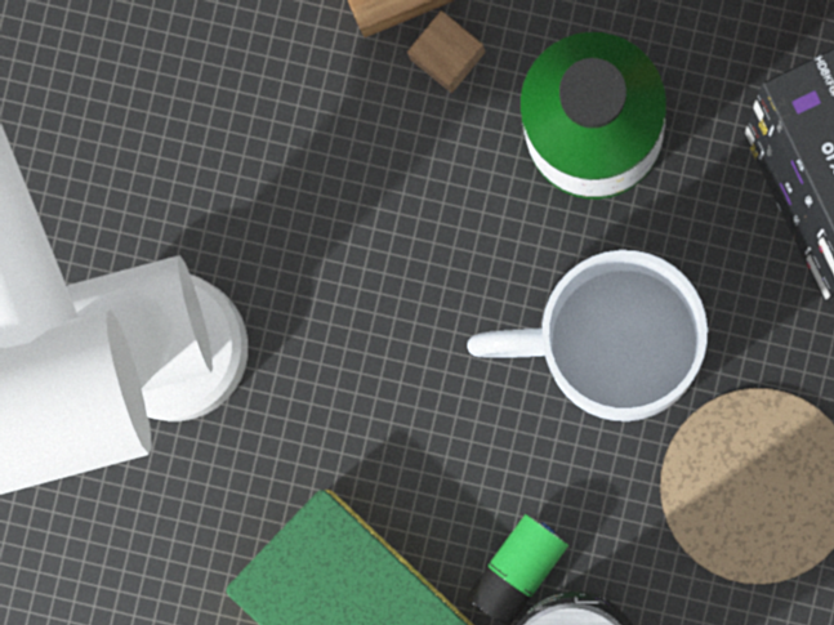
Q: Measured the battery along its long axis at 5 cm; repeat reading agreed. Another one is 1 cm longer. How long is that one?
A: 6 cm
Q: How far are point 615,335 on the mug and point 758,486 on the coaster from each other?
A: about 10 cm
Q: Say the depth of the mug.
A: about 145 cm
